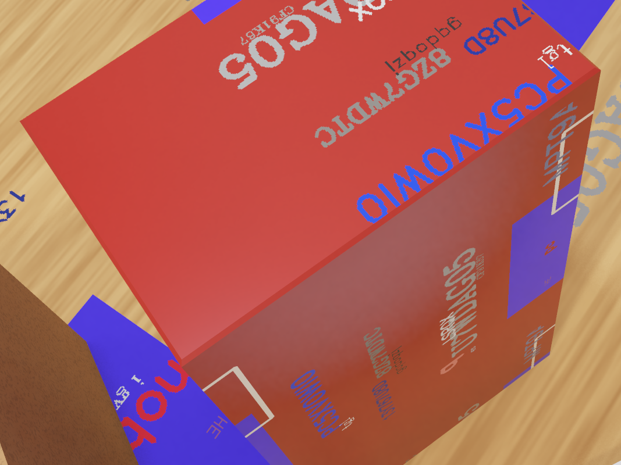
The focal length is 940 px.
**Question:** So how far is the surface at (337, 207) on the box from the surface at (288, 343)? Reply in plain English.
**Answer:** Close to 2.9 cm.

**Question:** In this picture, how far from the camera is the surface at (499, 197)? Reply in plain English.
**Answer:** The surface at (499, 197) sits about 18.7 cm away.

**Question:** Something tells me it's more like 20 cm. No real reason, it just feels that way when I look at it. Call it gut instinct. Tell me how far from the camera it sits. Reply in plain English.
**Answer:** Close to 18.7 cm.

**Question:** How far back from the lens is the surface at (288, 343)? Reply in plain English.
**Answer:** The camera is 17.8 cm from the surface at (288, 343).

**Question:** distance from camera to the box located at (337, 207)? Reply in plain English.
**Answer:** That's 16.7 cm.

